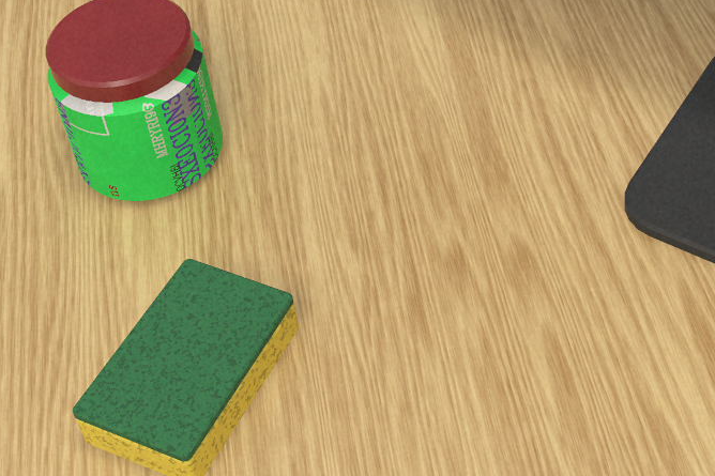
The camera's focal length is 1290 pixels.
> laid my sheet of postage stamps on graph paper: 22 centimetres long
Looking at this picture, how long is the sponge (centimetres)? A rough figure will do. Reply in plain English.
It's about 10 centimetres long.
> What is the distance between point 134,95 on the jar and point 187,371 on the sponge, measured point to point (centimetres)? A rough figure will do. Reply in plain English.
15 centimetres or so.
